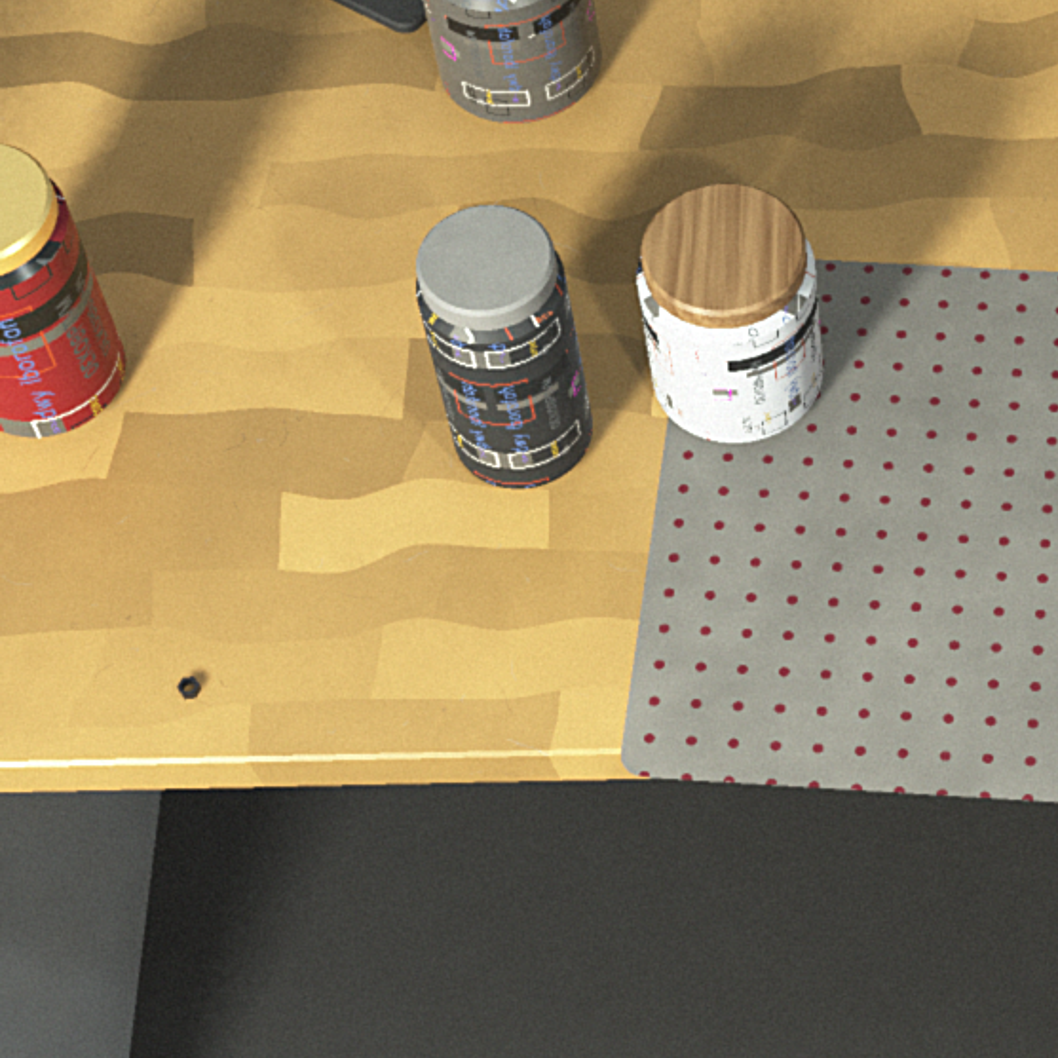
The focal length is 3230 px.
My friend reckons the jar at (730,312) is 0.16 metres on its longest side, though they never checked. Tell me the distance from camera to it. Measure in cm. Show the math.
Actual span ≈ 13.1 cm
Edges: (717, 186), (743, 441)
Span in pixels = √((743 − 717)² + (441 − 186)²) = 256 px
Distance = focal length × actual span / span in pixels = 3230 × 13.1 / 256 = 165.3 cm
